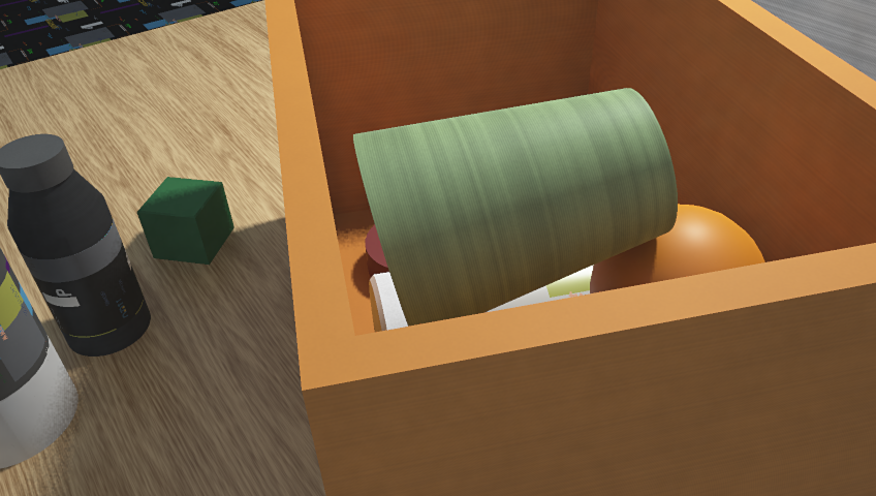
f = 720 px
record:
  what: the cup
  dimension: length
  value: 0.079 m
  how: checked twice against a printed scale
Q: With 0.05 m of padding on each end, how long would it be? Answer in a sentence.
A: Going by the figure you gave, it's 0.179 m.
